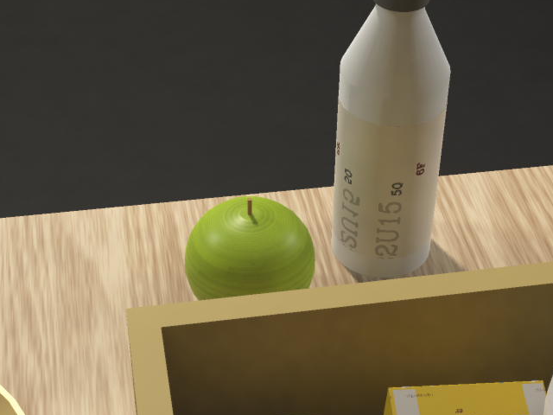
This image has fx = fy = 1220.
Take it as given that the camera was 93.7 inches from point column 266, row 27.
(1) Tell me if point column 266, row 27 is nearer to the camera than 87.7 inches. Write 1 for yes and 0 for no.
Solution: 0
